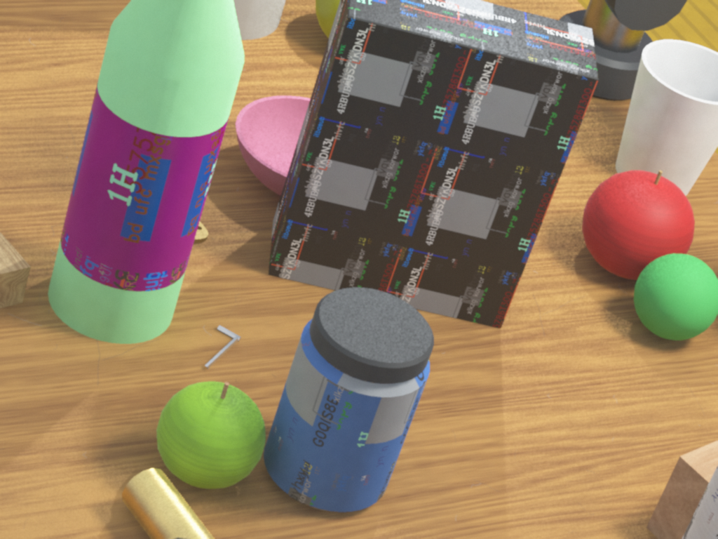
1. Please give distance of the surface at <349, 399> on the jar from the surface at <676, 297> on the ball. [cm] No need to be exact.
Roughly 32 cm.
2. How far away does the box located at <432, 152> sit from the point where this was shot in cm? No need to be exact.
About 135 cm from the camera.
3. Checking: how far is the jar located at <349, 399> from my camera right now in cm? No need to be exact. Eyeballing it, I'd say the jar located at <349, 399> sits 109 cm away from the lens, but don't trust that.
119 cm.
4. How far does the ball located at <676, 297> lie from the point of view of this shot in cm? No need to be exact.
Maybe 143 cm.
